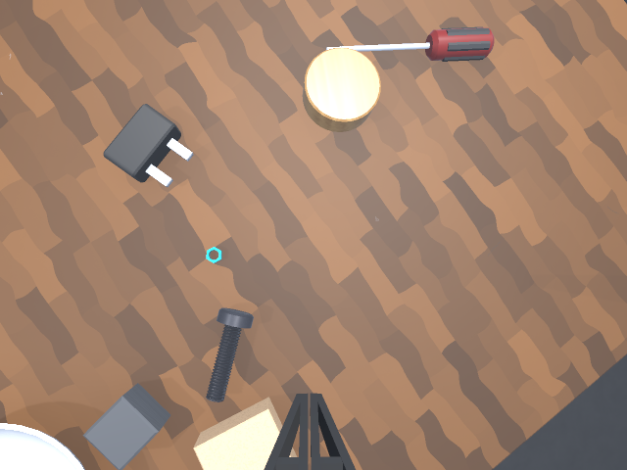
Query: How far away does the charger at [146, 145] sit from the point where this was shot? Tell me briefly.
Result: 10 in, roughly.
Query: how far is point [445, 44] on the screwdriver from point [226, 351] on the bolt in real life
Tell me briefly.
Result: Close to 10 in.
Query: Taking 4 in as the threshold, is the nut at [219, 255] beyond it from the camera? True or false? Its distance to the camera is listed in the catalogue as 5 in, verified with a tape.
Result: True
